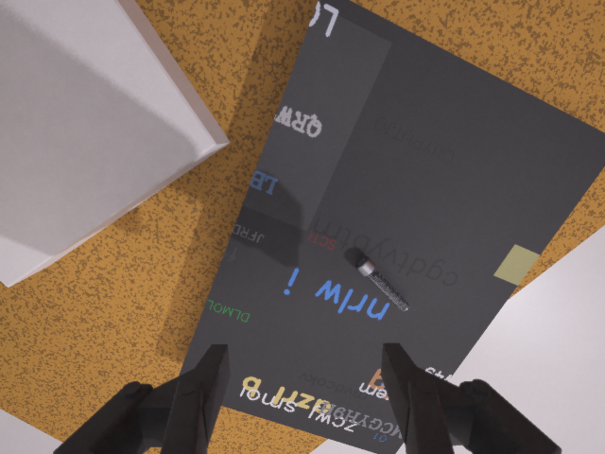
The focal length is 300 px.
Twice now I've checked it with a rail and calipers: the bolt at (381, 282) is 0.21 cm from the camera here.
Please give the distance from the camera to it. Roughly 13.1 cm. The 0.21 cm figure must have the wrong number or unit.
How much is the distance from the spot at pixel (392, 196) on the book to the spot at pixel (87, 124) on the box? 12.1 cm
